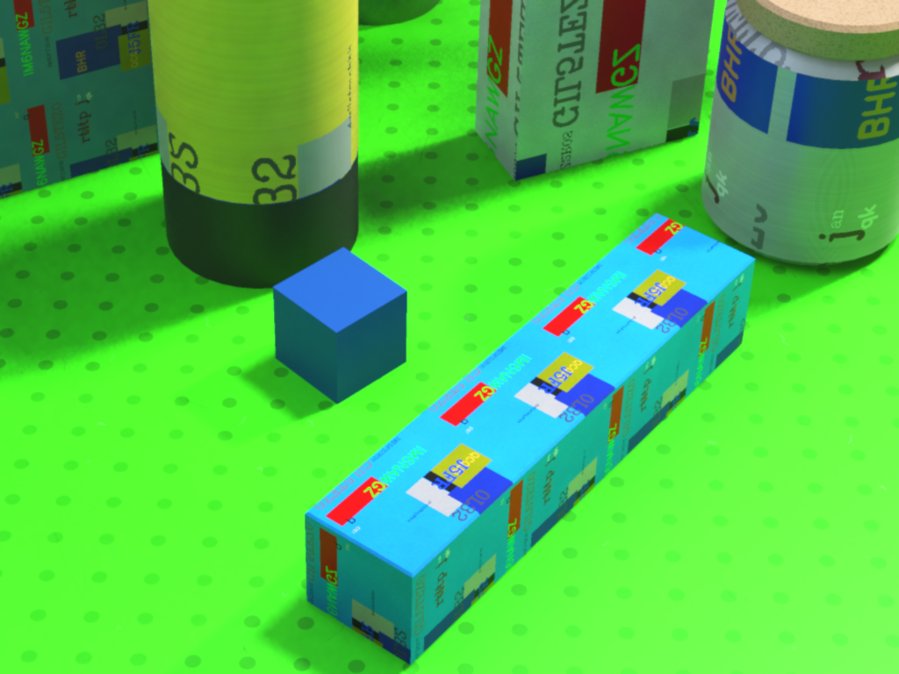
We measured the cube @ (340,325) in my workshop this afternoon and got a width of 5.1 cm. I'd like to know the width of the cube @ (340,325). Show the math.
Actual size ≈ 5.1 cm (given)
Answer: 5.1 cm
